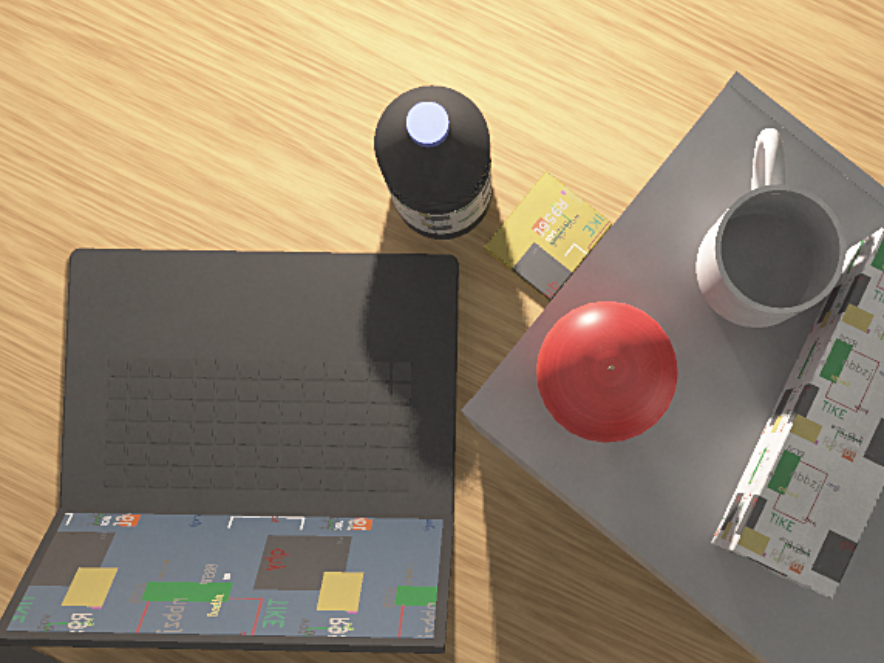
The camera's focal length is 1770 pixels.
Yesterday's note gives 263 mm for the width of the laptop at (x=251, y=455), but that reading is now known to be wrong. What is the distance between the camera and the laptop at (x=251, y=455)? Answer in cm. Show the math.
Actual size: about 34.1 cm
Endpoints: (62, 447), (455, 454)
Apparent size = sqrt((455 - 62)^2 + (454 - 447)^2) = 393 px
Distance = focal length * actual size / apparent size = 1770 * 34.1 / 393 = 153.6 cm
